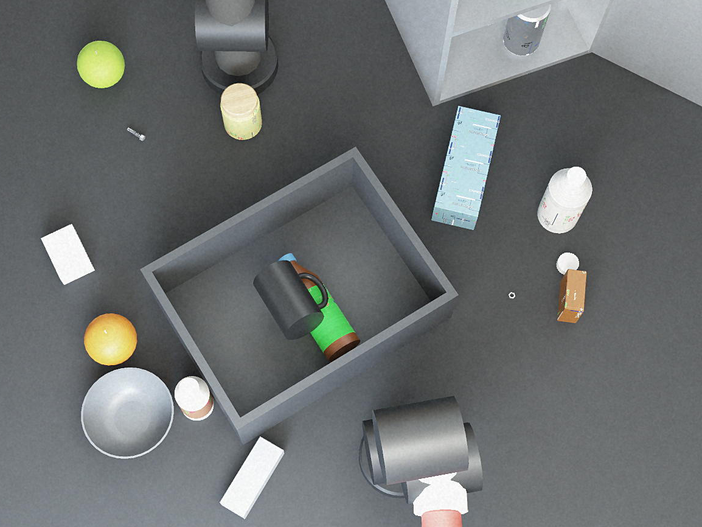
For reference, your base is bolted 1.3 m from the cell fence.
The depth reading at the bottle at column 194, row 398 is 1.7 m.
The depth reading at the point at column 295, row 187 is 1.8 m.
